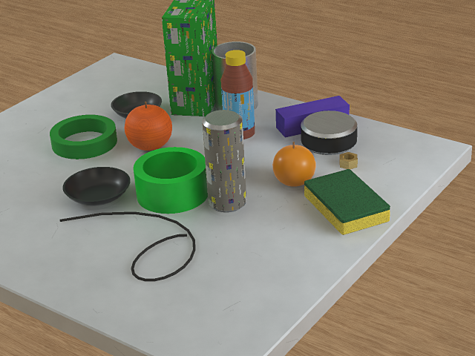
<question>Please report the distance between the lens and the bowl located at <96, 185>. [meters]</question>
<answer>~1.38m</answer>
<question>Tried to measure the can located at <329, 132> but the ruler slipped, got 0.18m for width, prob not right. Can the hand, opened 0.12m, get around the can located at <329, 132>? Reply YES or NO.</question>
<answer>YES</answer>
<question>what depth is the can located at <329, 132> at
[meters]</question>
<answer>~1.41m</answer>
